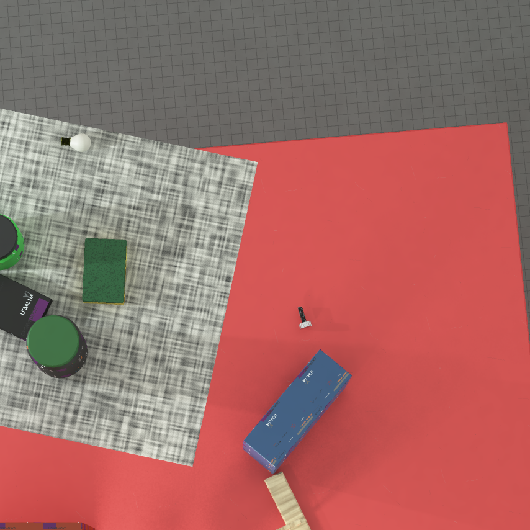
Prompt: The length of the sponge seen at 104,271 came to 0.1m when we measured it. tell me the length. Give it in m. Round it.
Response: 0.1m.

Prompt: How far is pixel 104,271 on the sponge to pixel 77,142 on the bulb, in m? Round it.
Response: Approximately 0.2m.

